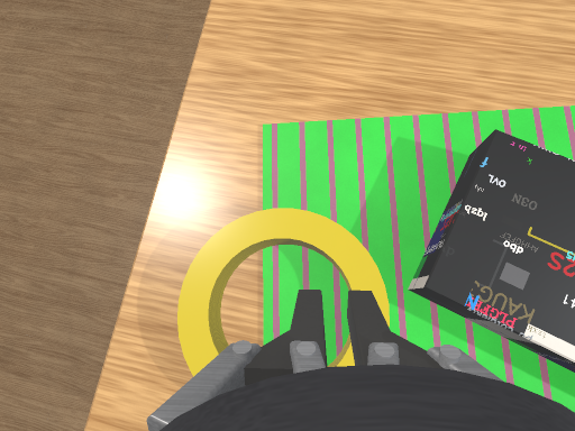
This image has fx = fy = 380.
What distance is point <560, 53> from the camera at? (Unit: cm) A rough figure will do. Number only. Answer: 24
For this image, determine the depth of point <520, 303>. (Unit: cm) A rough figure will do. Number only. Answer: 17
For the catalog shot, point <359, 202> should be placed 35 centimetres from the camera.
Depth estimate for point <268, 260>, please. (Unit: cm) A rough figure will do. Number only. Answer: 22
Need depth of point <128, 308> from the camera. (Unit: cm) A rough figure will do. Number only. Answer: 23
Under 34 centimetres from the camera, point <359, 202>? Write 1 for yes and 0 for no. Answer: 1
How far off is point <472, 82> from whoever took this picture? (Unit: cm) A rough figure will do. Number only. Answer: 24
